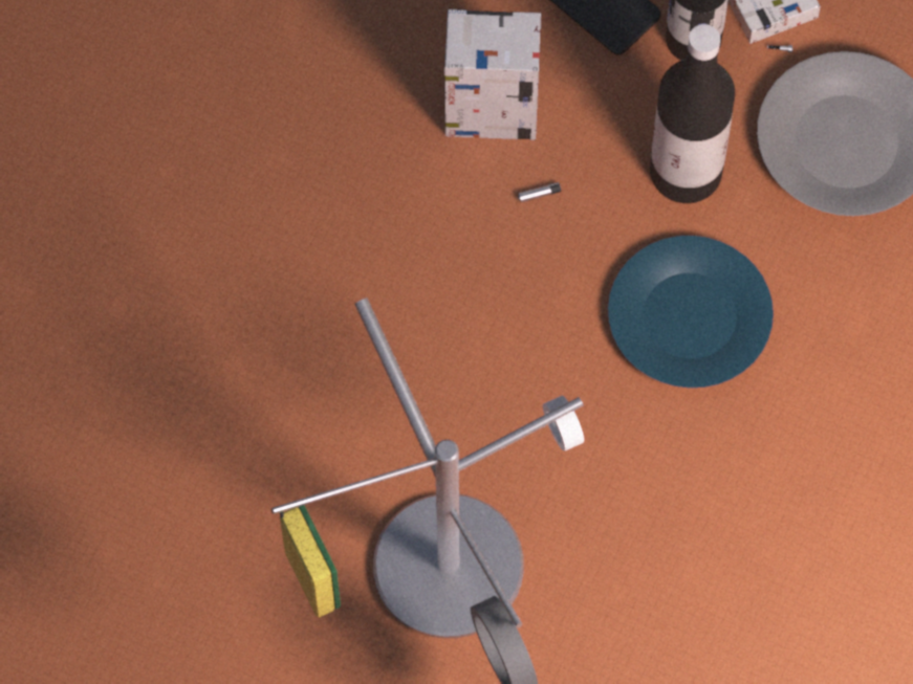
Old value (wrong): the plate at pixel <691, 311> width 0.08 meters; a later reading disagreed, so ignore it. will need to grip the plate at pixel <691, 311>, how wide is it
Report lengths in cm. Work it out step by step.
Distance from the camera ≈ 344.1 cm
Edge pixels: (608, 312), (773, 312)
Apparent size = 773 − 608 = 165 px
Focal length ≈ 3370 px
Real size = distance from the camera × apparent size / focal length = 344.1 × 165 / 3370 = 16.8 cm
